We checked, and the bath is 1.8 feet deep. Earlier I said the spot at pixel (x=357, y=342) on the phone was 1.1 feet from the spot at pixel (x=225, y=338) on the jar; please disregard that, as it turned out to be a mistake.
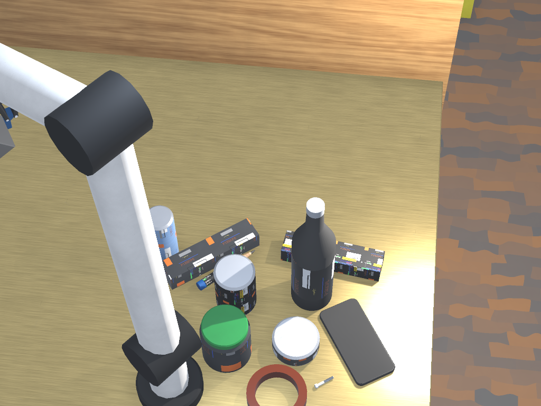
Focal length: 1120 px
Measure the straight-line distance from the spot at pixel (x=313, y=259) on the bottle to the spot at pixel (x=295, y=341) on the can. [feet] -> 0.6 feet
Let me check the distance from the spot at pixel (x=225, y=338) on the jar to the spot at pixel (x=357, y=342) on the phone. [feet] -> 0.8 feet
